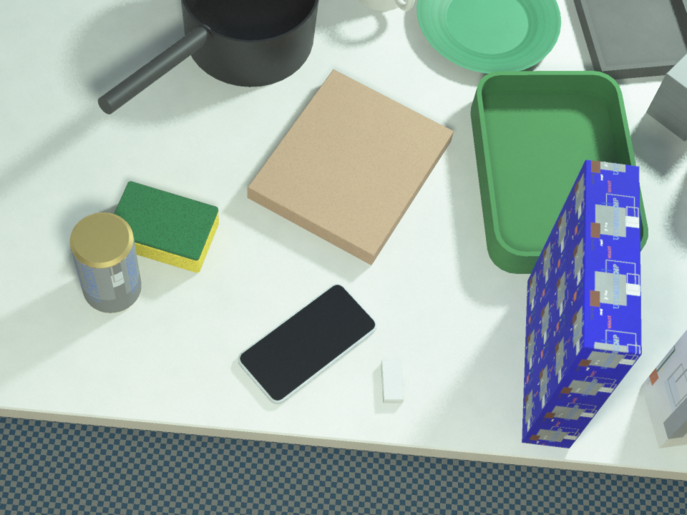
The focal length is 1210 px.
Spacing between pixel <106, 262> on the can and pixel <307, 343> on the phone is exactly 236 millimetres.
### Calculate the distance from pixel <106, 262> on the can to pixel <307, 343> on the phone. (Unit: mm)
236 millimetres

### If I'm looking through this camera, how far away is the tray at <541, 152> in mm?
Approximately 1439 millimetres

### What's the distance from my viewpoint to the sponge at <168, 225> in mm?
Approximately 1320 millimetres

